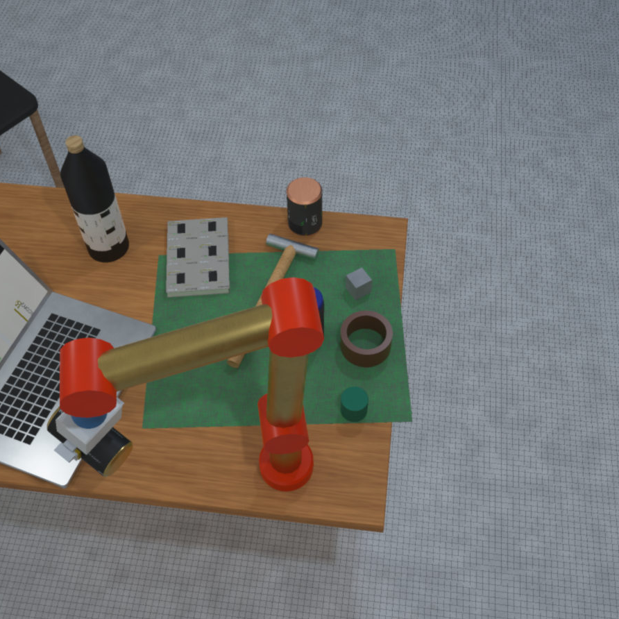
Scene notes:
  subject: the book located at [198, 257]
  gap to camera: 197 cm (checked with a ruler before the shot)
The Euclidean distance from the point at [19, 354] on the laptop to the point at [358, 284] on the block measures 74 cm.
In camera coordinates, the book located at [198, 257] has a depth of 197 cm.
